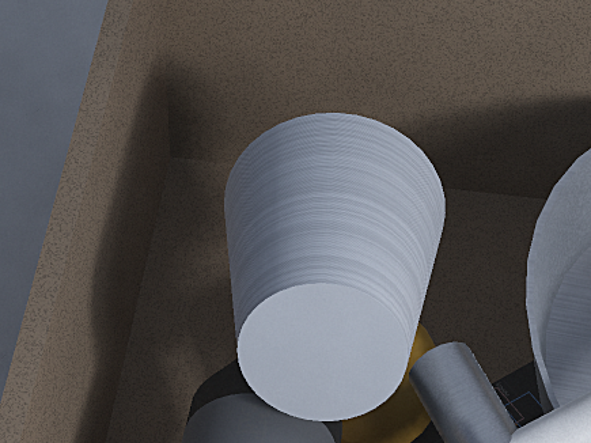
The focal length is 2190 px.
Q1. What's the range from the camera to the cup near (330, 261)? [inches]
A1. 31.6 inches

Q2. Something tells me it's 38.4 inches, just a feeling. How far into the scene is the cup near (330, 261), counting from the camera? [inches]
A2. 31.6 inches

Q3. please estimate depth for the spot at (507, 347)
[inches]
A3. 39.8 inches

